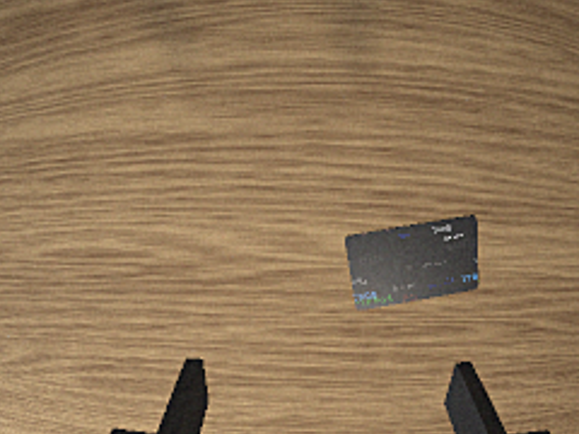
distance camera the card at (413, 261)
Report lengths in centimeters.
25.6 cm
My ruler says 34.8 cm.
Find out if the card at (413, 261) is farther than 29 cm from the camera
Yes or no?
Yes
